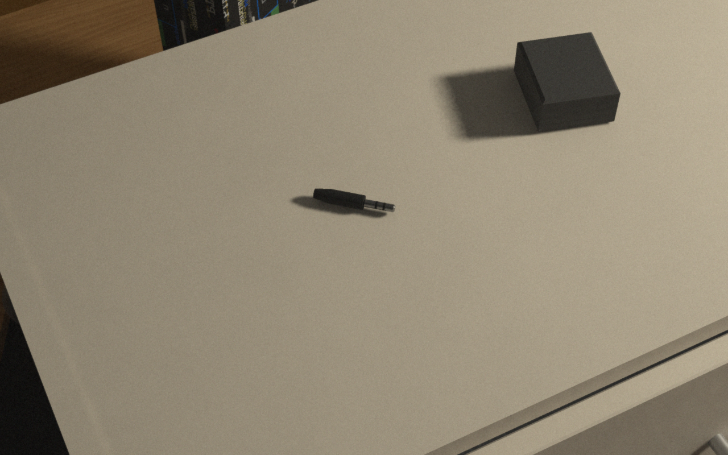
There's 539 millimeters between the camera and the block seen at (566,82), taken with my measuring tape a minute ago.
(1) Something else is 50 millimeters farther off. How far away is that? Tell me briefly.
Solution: It works out to 589 millimeters.
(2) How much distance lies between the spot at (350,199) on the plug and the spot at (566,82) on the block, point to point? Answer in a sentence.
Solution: Between the spot at (350,199) on the plug and the spot at (566,82) on the block, the distance is 115 millimeters.
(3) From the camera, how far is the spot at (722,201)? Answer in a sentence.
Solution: Measured from the camera, the spot at (722,201) is 521 millimeters away.
